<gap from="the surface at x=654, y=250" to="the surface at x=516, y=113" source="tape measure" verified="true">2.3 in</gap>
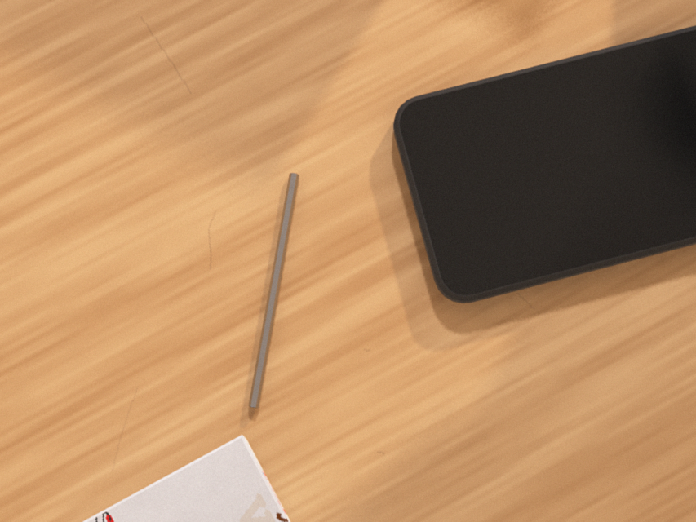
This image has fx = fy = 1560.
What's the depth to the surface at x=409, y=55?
18.9 in.

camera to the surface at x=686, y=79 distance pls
18.6 in.

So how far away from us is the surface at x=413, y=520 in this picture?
18 in.

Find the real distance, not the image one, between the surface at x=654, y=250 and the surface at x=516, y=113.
2.3 in.

